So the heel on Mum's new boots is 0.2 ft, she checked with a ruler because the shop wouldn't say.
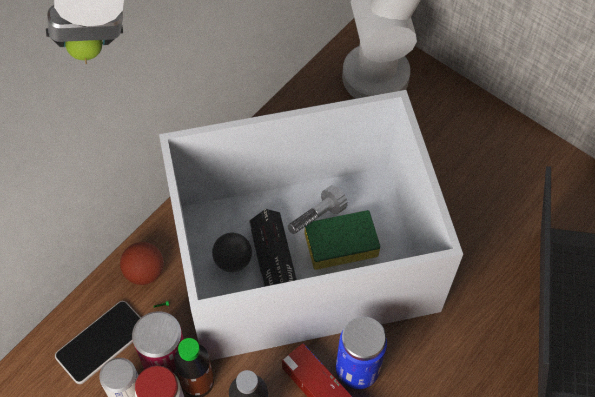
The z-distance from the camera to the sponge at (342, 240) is 5.1 ft.
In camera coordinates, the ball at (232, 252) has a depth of 4.9 ft.
